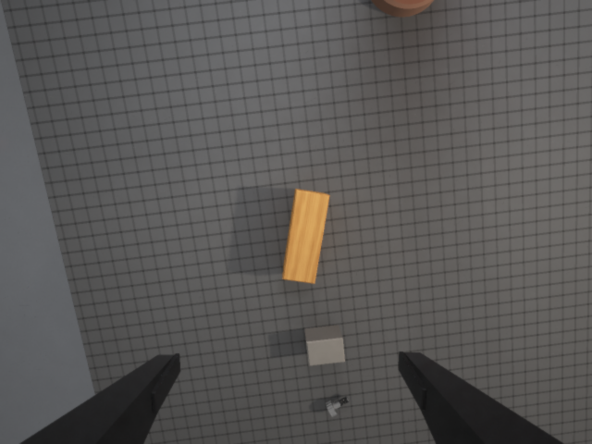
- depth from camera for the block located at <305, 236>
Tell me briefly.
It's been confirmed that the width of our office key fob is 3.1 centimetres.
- Seen from the camera, the block located at <305, 236> lies at a depth of 32.8 centimetres.
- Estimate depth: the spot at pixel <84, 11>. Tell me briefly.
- Seen from the camera, the spot at pixel <84, 11> lies at a depth of 33.4 centimetres.
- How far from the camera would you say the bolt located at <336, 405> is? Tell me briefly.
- The bolt located at <336, 405> sits 39.7 centimetres from the camera.
